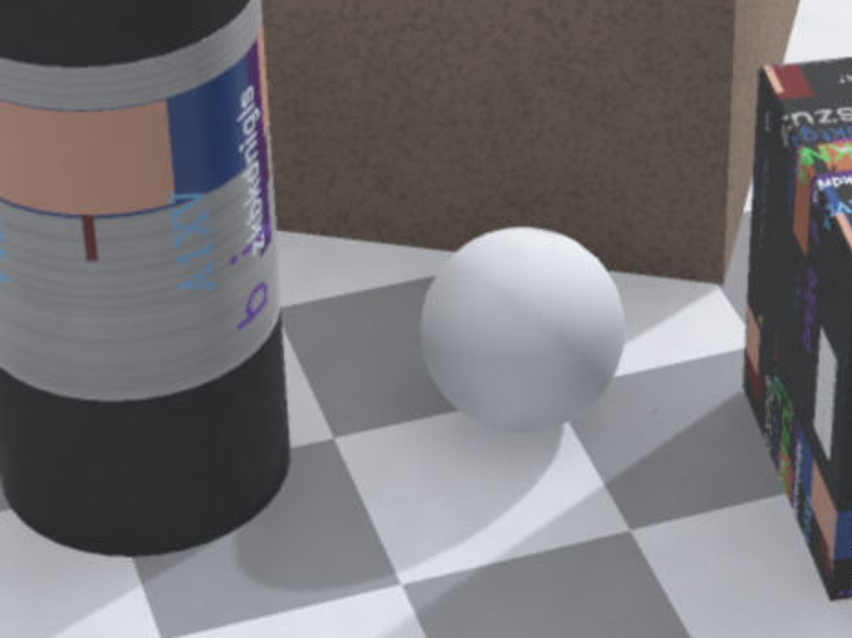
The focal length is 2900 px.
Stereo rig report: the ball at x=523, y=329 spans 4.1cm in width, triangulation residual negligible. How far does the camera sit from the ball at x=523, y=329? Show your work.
Physical span = 4.1 cm (your figure)
Edge pixels: (422, 330), (623, 330)
Span in the image = 623 − 422 = 201 px
Distance = focal length × physical span ÷ span in the image = 2900 × 4.1 ÷ 201 = 59.2 cm
